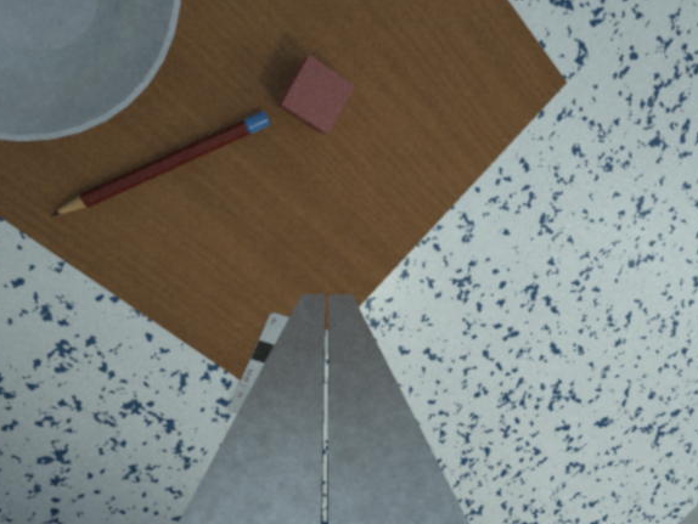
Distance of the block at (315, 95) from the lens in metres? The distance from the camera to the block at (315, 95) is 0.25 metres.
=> 0.25 meters.
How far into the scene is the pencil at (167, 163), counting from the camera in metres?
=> 0.26 meters.
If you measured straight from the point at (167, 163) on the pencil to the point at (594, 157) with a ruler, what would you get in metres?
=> 0.281 meters.
